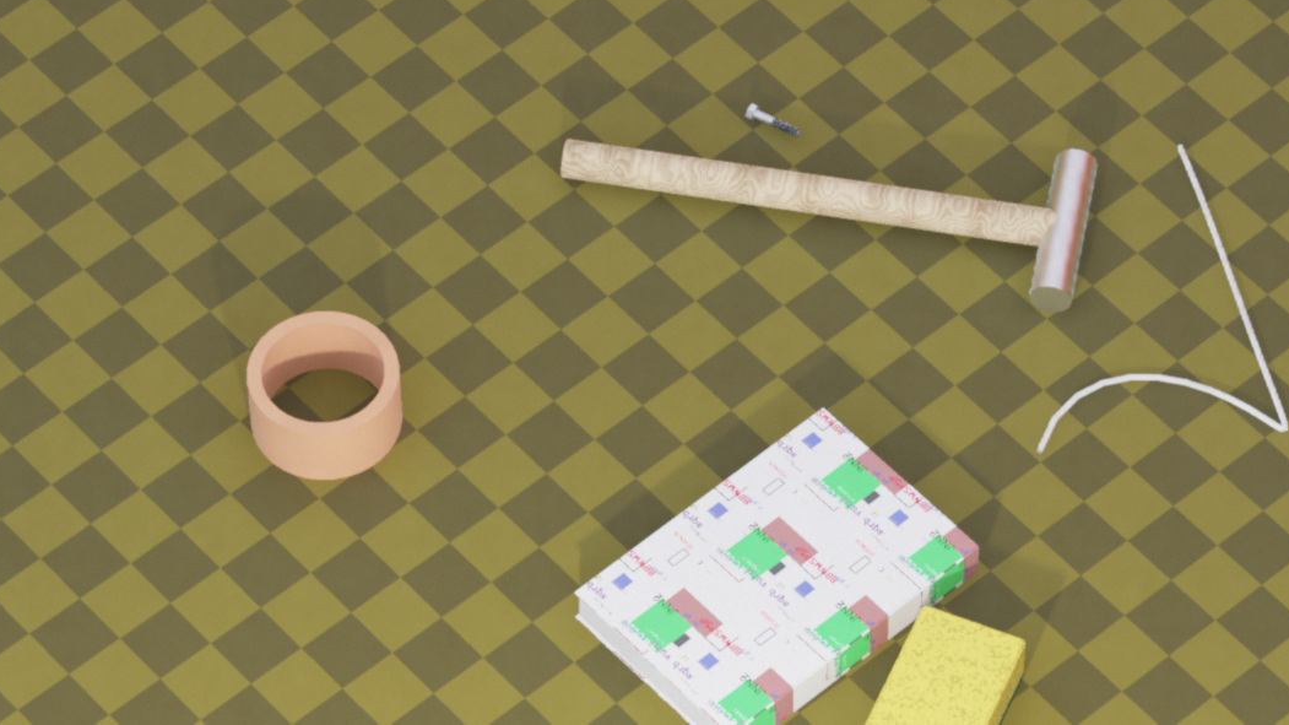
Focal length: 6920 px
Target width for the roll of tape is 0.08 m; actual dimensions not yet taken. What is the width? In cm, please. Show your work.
Distance from the camera ≈ 423.7 cm
Endpoints: (249, 400), (400, 390)
Size in pixels = √((400 − 249)² + (400 − 390)²) = 151 px
True size = distance from the camera × size in pixels / focal length = 423.7 × 151 / 6920 = 9.2 cm
